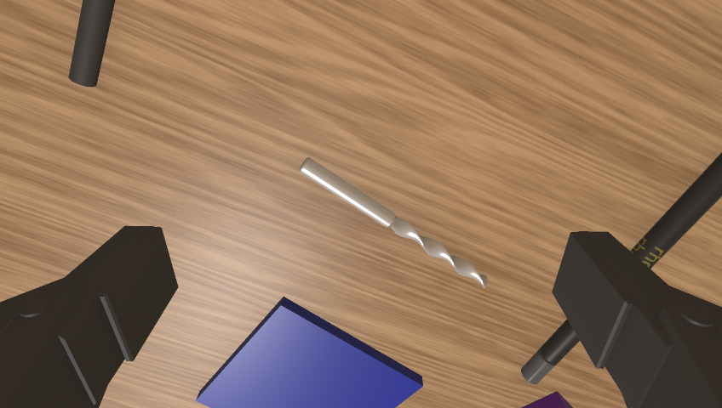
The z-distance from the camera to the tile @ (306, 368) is 17 centimetres.
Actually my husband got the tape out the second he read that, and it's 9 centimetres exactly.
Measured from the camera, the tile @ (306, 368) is 9 centimetres away.
